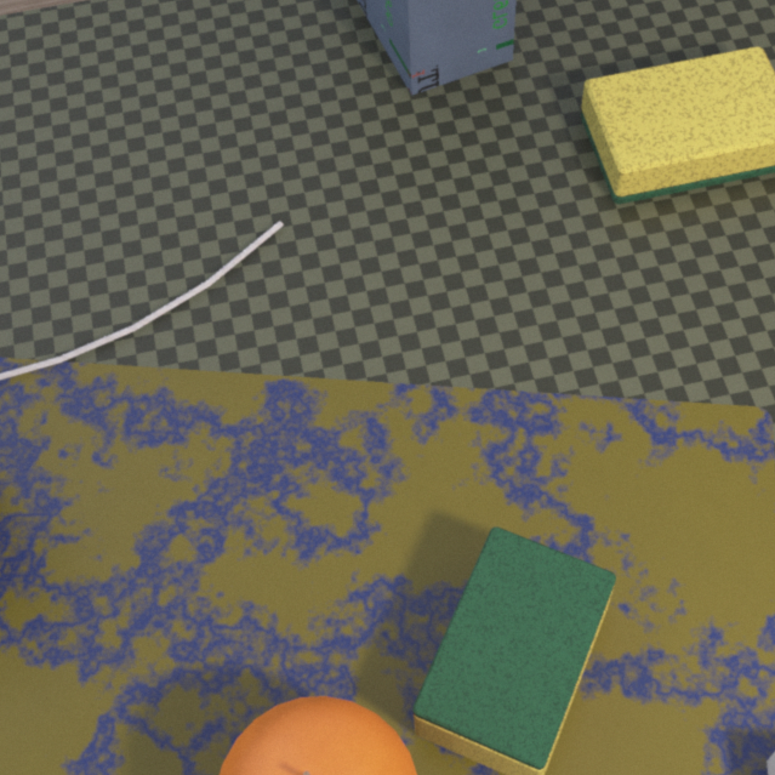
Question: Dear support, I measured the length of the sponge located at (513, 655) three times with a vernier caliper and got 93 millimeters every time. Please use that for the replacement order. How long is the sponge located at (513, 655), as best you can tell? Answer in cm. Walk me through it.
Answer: True span ≈ 9.3 cm (given)
Answer: 9.3 cm
